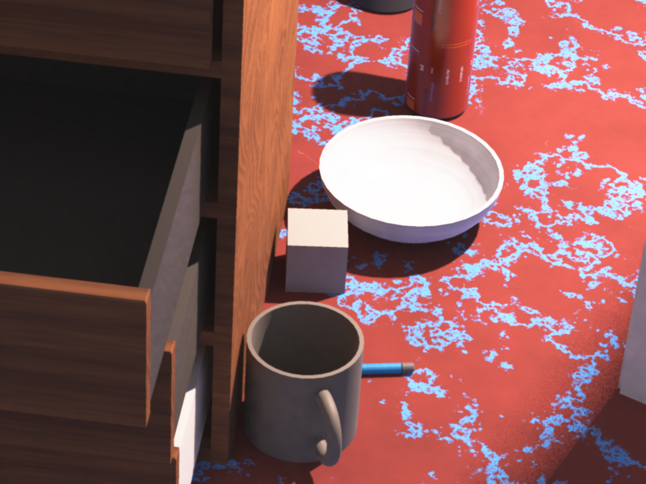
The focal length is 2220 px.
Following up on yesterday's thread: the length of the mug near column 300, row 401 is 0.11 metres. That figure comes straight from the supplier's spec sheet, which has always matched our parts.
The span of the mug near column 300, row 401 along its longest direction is 0.11 metres.
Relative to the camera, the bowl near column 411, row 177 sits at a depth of 1.76 metres.
